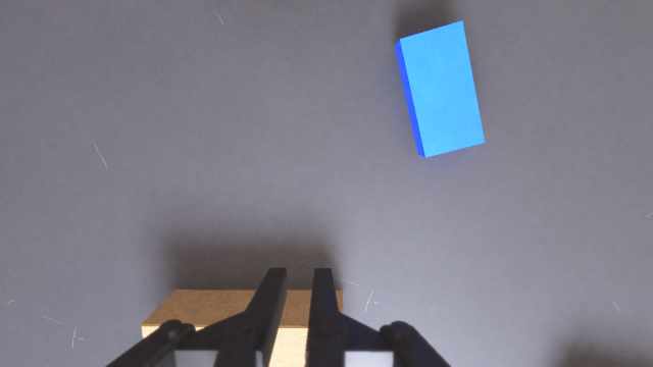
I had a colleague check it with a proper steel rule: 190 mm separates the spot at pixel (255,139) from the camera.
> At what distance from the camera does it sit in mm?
190 mm
